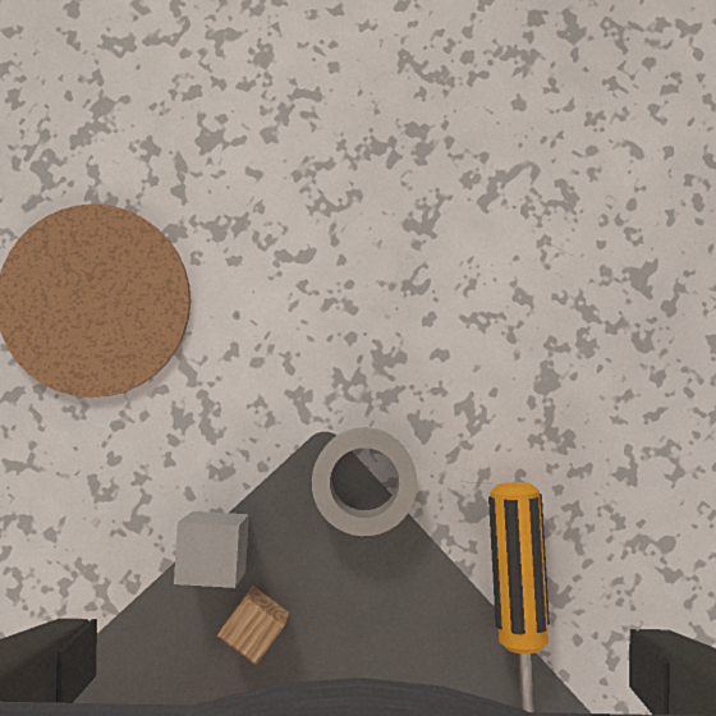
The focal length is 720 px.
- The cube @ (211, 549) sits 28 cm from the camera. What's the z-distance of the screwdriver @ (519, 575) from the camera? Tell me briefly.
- Depth: 28.2 cm.
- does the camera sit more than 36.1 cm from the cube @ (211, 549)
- No.
